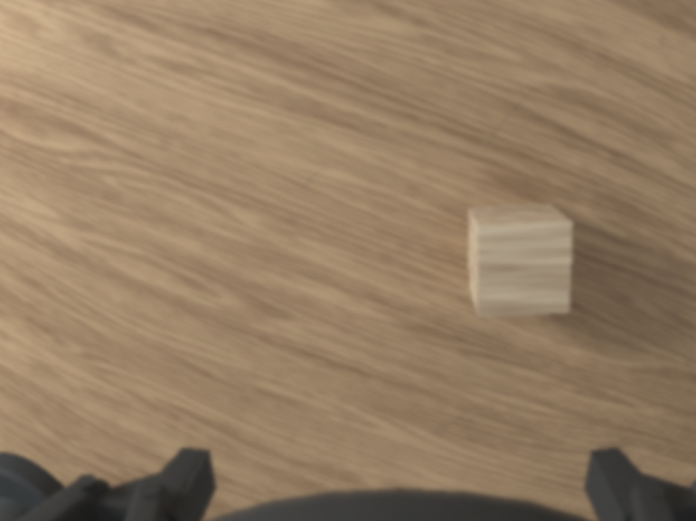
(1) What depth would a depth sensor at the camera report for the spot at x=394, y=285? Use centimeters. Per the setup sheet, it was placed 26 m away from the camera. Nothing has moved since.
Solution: I think there's been a mix-up: it looks like 25.6 cm, not 26 m.
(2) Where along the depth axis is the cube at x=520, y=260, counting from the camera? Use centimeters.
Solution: 21 cm
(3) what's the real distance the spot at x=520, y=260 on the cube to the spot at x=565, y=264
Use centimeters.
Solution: 1.8 cm
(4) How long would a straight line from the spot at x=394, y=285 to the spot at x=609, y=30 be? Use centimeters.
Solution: 14.8 cm
